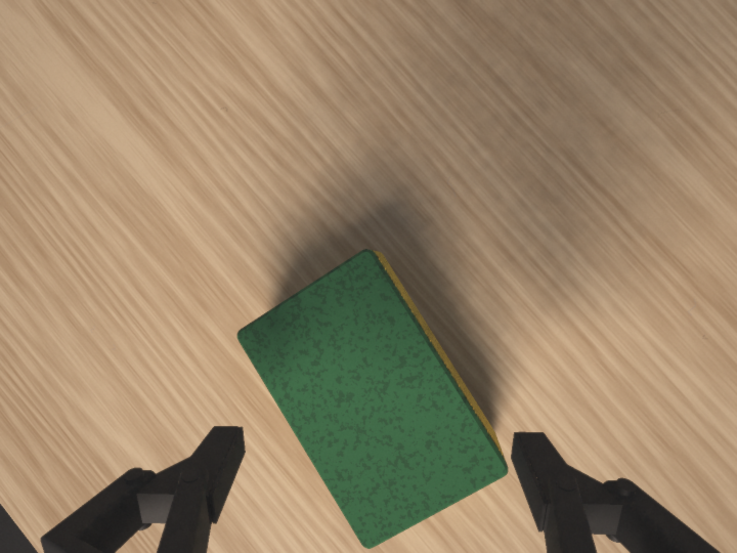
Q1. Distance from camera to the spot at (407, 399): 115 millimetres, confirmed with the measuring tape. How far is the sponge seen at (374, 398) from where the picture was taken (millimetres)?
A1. 116 millimetres

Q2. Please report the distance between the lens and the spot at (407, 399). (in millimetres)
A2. 115 millimetres

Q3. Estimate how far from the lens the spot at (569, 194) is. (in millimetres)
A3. 131 millimetres

